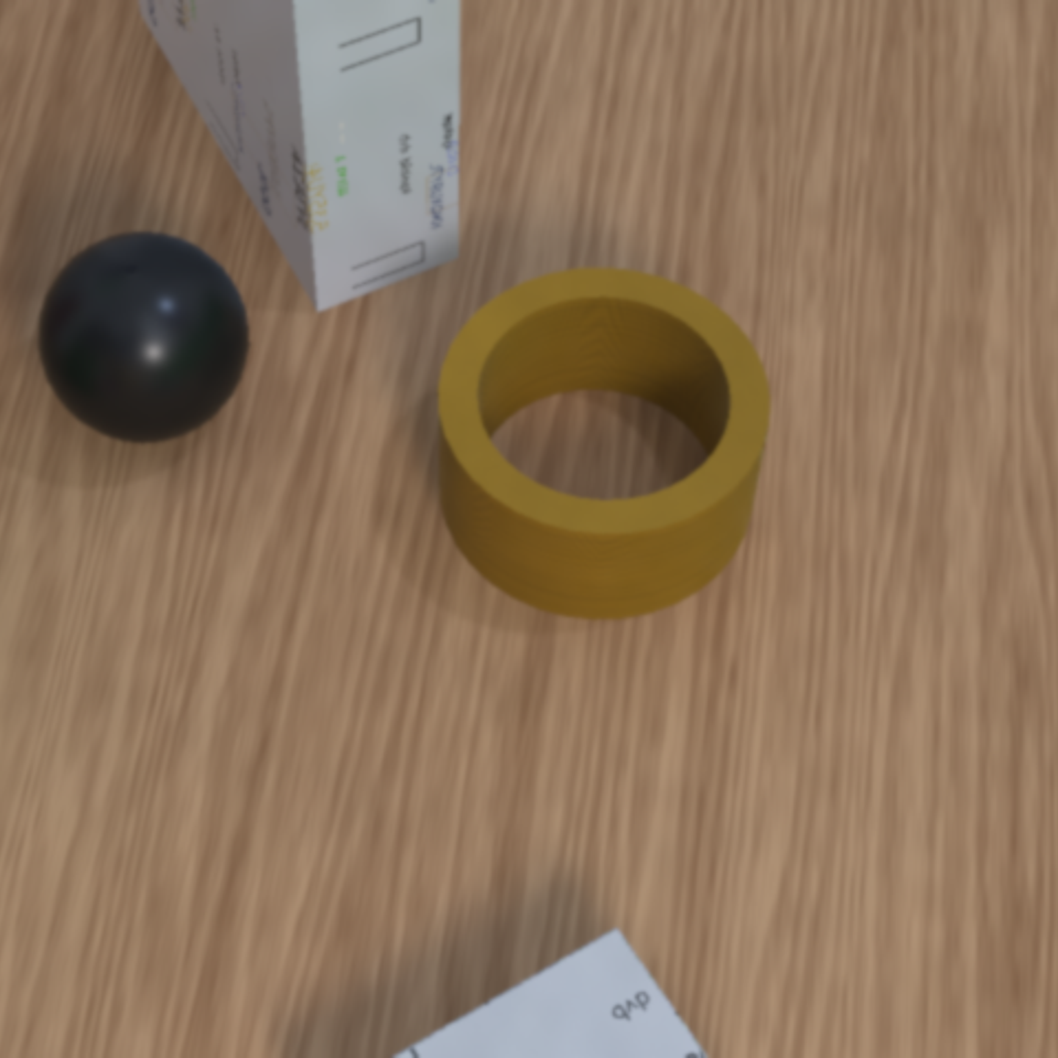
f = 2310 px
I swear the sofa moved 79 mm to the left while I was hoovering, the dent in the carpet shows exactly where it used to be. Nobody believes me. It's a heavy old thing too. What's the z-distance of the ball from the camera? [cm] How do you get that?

Physical size ≈ 6.4 cm
Edges: (38, 337), (247, 337)
Size in the image = 247 − 38 = 209 px
Depth = focal length × physical size / size in the image = 2310 × 6.4 / 209 = 70.7 cm
